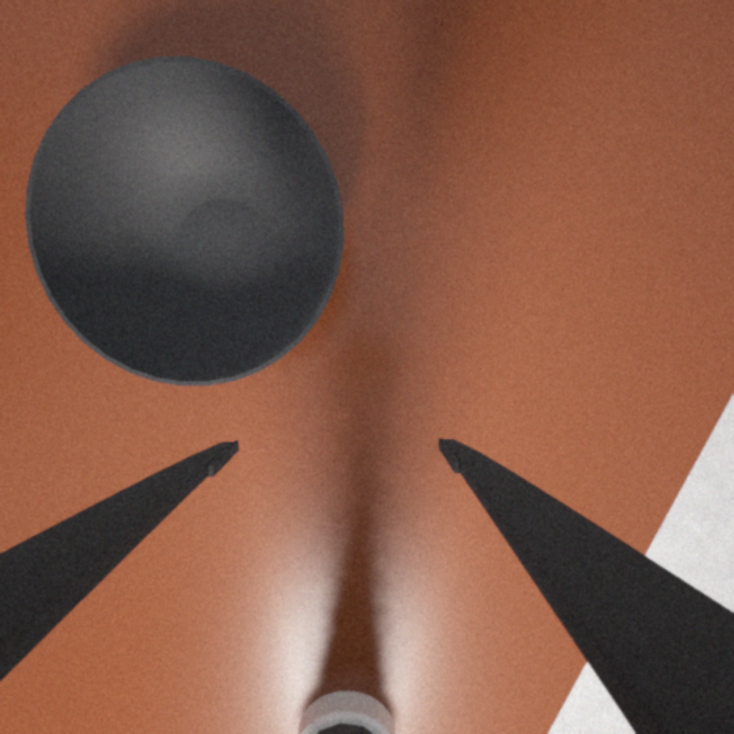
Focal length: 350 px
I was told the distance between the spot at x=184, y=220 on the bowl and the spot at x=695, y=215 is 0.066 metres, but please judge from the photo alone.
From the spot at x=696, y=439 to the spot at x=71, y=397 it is 0.518 metres.
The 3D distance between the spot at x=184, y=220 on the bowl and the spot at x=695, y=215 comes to 0.395 metres.
